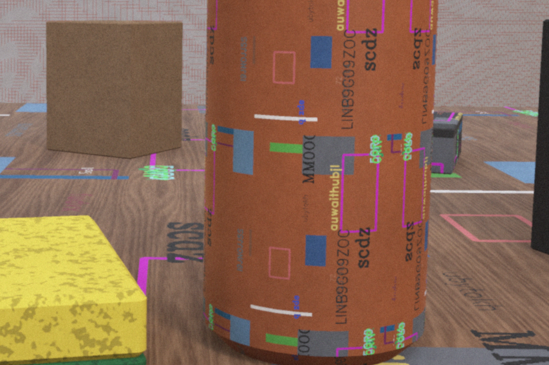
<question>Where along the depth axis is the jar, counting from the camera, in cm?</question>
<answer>About 26.6 cm.</answer>
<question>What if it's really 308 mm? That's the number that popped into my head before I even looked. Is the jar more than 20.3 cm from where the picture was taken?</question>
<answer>Yep.</answer>
